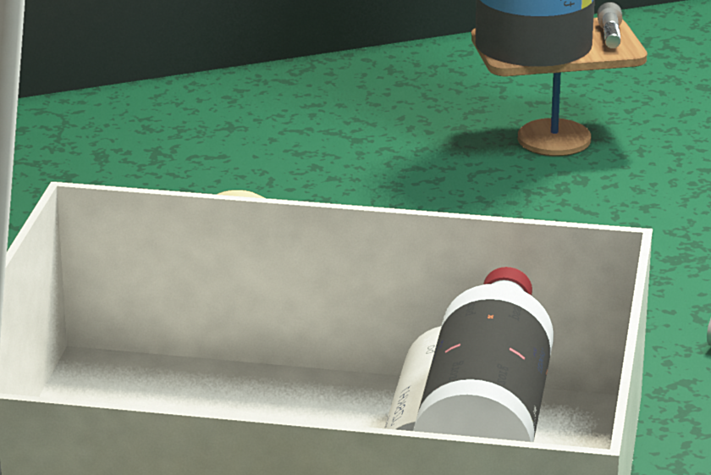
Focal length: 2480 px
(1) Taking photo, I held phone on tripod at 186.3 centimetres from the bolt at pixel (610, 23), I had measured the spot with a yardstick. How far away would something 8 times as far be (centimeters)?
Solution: 1490.4 centimetres
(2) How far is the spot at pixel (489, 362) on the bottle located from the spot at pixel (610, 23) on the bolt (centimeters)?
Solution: 56.3 centimetres
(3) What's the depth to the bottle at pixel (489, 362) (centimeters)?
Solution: 136.2 centimetres
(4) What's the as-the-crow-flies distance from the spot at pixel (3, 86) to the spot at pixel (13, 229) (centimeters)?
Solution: 77.1 centimetres
